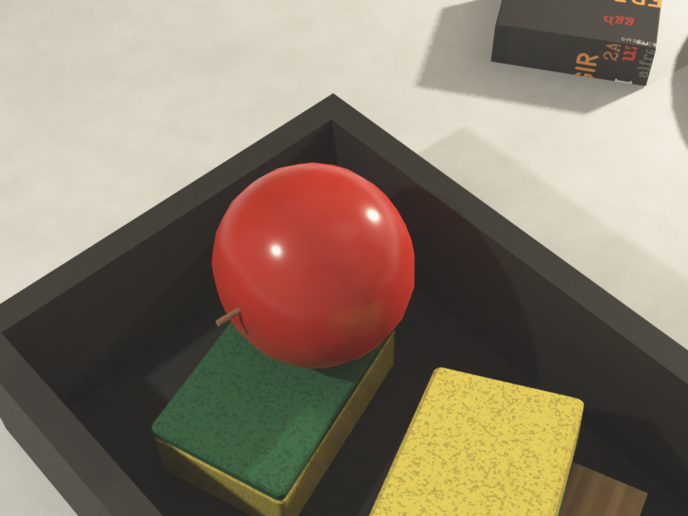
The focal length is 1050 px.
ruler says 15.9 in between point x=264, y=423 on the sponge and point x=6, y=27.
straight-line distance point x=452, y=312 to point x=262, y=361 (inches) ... 4.6
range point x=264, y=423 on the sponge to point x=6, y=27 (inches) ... 15.9
